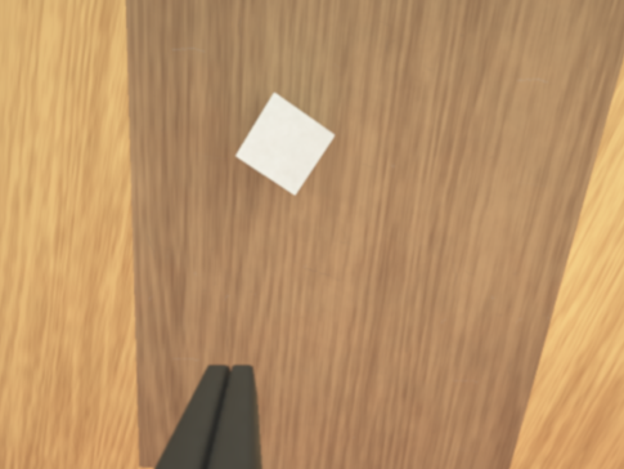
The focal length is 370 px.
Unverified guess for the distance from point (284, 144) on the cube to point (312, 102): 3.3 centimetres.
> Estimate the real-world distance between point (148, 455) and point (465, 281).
Close to 23.3 centimetres.
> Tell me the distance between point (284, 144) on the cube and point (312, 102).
The distance is about 4.1 centimetres.
